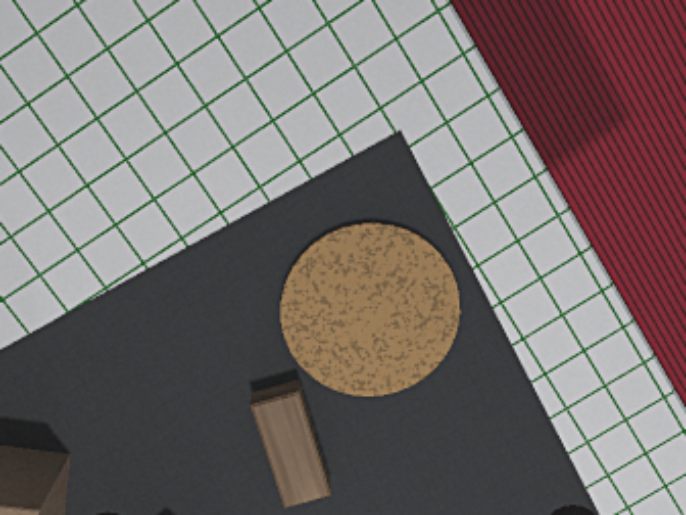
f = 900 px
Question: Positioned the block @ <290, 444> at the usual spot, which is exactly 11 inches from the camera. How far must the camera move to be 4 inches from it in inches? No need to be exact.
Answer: That comes to 7 inches.

